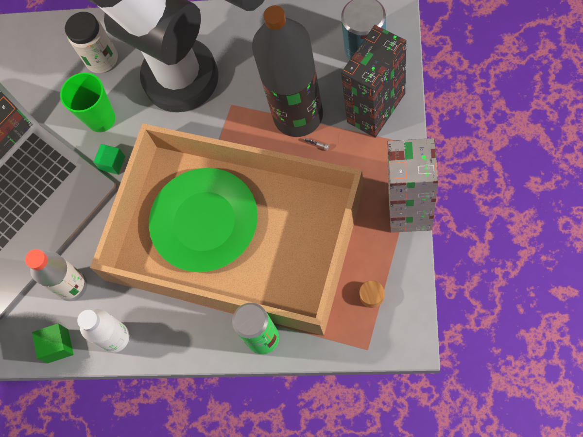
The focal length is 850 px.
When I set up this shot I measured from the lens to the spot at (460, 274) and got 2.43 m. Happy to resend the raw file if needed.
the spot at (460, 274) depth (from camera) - 2.43 m.
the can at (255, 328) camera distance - 1.3 m.
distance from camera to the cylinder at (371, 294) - 1.42 m.
